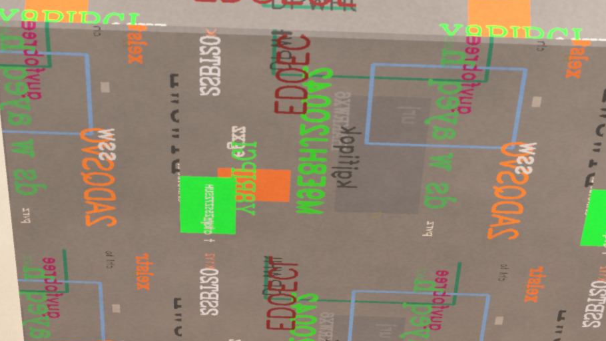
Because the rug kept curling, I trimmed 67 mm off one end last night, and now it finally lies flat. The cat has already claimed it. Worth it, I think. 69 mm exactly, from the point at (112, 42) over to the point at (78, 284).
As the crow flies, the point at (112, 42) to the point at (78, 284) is 69 mm.
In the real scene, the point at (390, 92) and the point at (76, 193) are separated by 57 mm, point to point.
